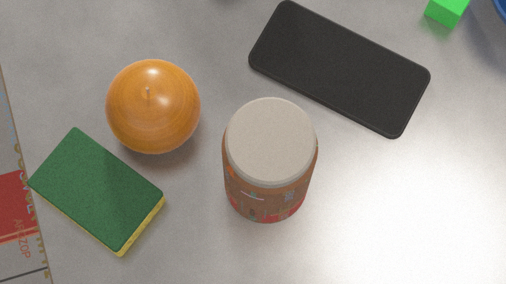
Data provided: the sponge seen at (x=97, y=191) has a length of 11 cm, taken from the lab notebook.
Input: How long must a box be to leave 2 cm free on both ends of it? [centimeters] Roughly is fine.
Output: 15
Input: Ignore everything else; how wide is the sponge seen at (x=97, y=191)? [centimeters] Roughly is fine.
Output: 7
